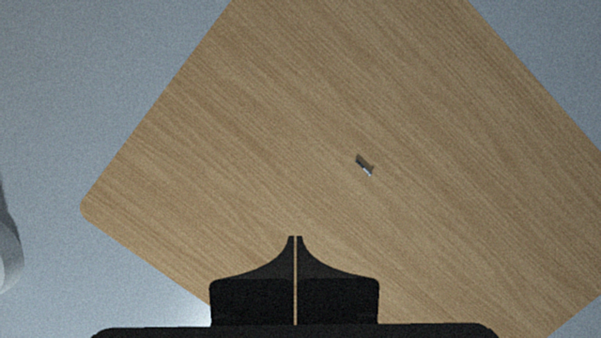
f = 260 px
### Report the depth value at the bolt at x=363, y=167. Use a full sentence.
The distance between the lens and the bolt at x=363, y=167 is 229 mm.

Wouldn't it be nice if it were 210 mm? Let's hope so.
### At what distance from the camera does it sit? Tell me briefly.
The depth at the bolt at x=363, y=167 is 229 mm.

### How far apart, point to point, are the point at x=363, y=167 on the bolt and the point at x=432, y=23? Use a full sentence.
The segment joining the point at x=363, y=167 on the bolt and the point at x=432, y=23 has a length of 129 mm.

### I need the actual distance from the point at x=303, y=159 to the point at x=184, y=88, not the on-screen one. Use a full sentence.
The distance from the point at x=303, y=159 to the point at x=184, y=88 is 117 mm.

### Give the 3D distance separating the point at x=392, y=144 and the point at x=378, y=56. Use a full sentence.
In the real scene, the point at x=392, y=144 and the point at x=378, y=56 are separated by 75 mm, point to point.

